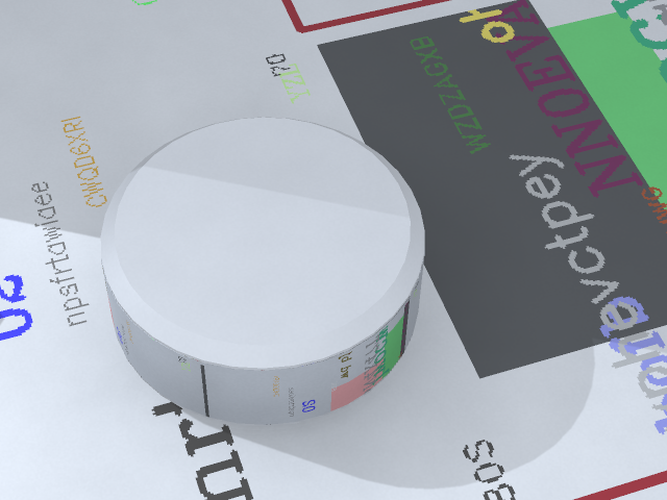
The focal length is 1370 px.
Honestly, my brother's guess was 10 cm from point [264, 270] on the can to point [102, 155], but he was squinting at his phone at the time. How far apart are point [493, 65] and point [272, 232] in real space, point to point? Just about 12.6 cm.
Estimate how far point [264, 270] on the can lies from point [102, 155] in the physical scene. ~9.5 cm
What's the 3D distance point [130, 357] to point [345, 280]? Around 6.2 cm.
